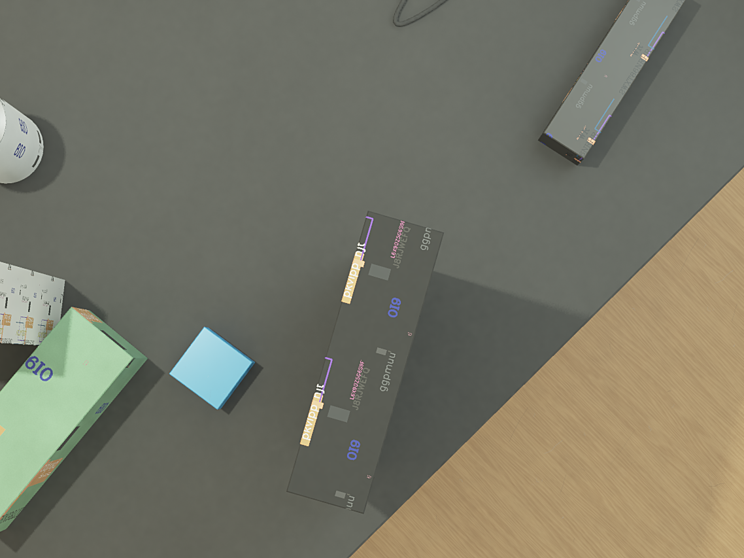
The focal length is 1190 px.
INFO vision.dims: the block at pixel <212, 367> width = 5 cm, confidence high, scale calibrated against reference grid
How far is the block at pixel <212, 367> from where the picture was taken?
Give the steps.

Real size ≈ 5.0 cm (from the question)
Edges: (187, 349), (236, 386)
Size in pixels = √((236 − 187)² + (386 − 349)²) = 61 px
Distance from the camera = focal length × real size / size in pixels = 1190 × 5.0 / 61 = 97.5 cm
